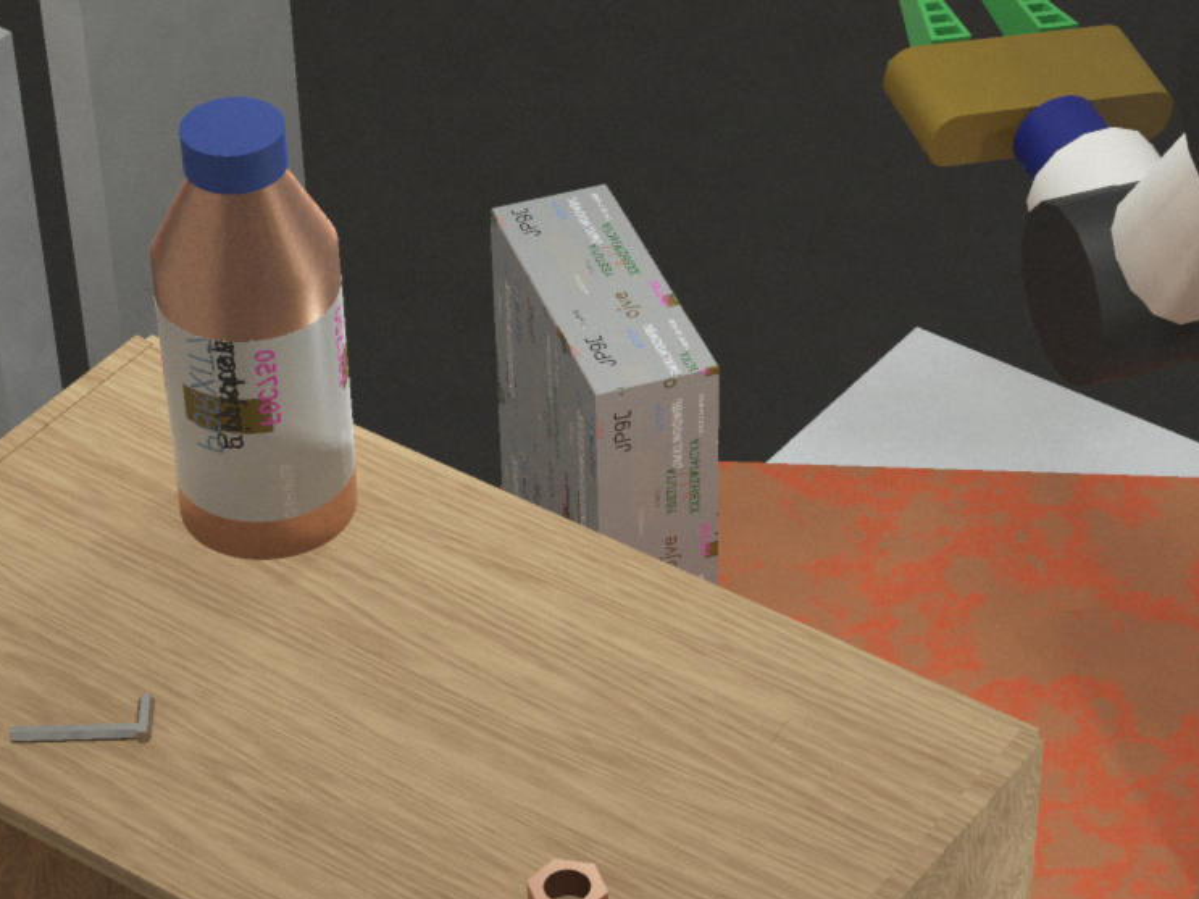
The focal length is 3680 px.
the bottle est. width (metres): 0.05
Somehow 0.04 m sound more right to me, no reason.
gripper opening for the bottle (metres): 0.05
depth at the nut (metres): 0.99
